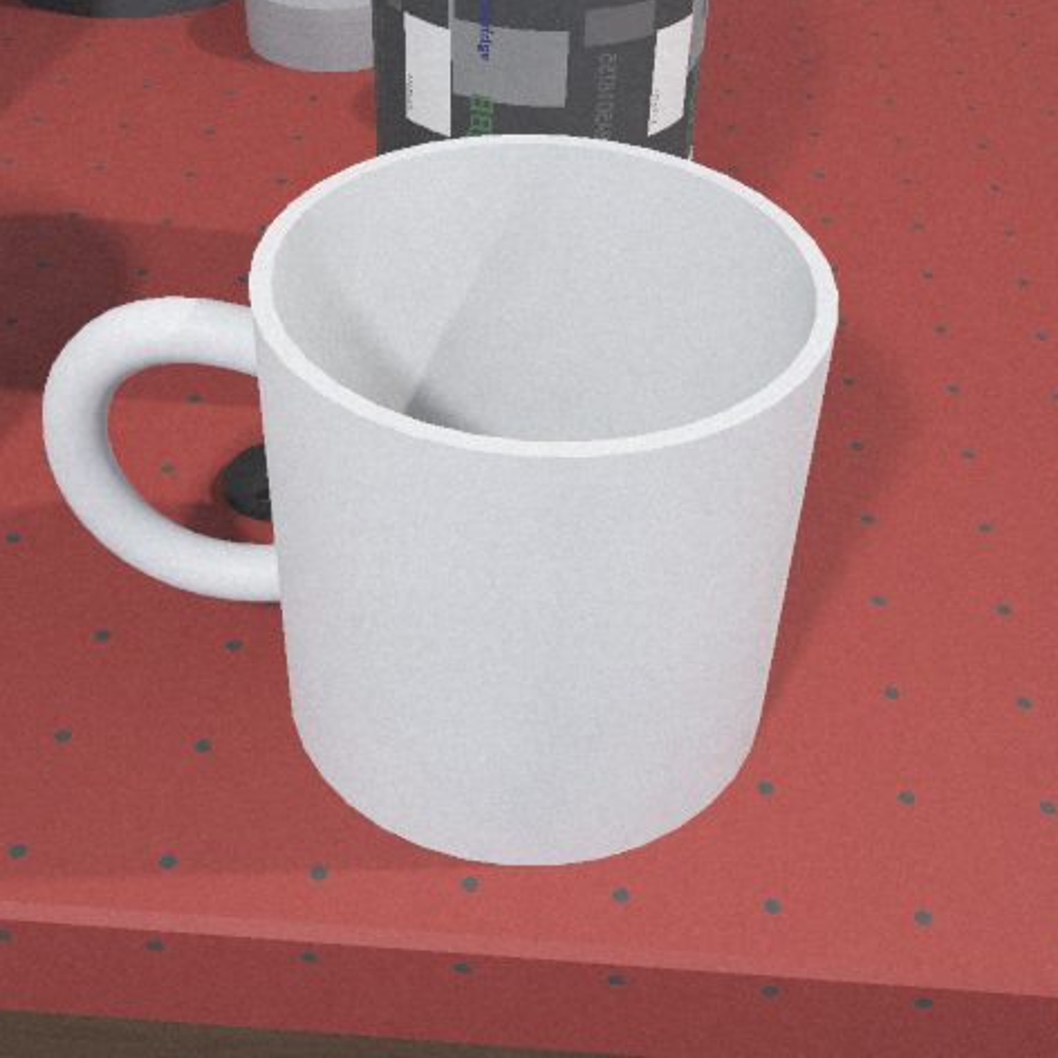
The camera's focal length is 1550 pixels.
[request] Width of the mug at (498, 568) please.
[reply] 0.118 m
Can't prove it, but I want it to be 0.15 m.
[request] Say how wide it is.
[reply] 0.118 m
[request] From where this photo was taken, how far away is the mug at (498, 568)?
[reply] 0.206 m
